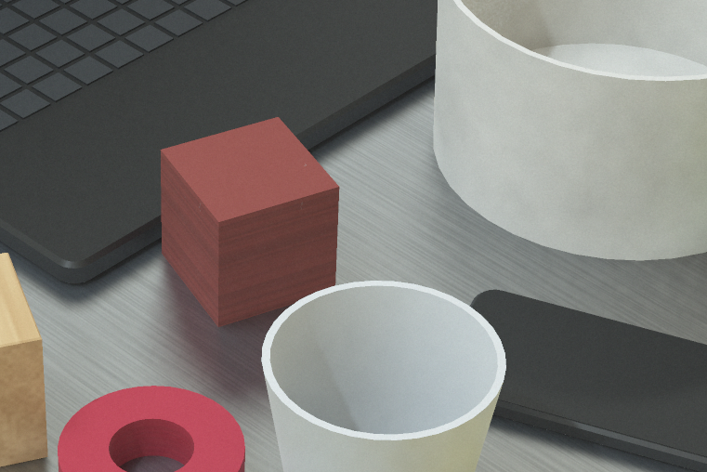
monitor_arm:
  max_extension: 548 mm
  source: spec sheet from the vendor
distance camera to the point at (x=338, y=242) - 1102 mm
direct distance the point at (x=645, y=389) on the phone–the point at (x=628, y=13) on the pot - 255 mm
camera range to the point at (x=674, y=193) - 1078 mm
